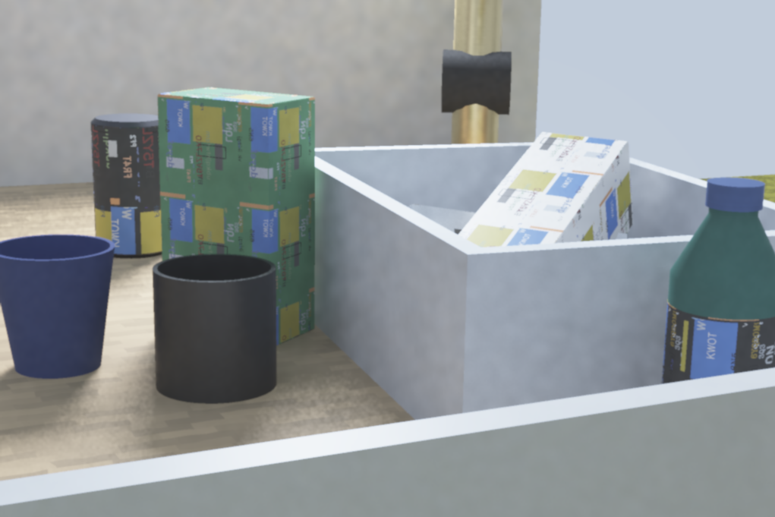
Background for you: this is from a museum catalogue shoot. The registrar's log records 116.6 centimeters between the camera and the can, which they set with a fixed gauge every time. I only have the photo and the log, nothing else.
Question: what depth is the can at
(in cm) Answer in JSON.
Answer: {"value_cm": 116.6}

